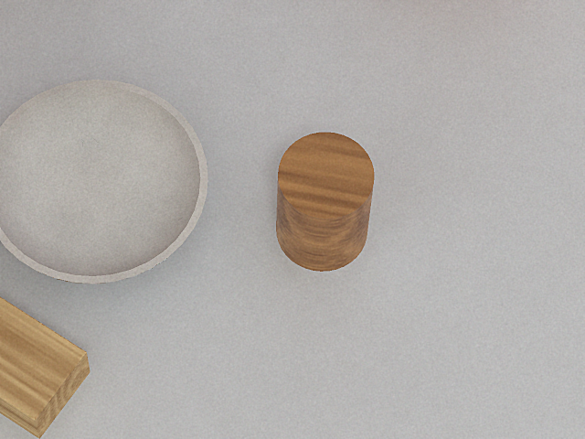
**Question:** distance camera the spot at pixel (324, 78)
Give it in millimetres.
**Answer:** 896

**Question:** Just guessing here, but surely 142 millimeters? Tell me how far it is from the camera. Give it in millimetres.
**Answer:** 896

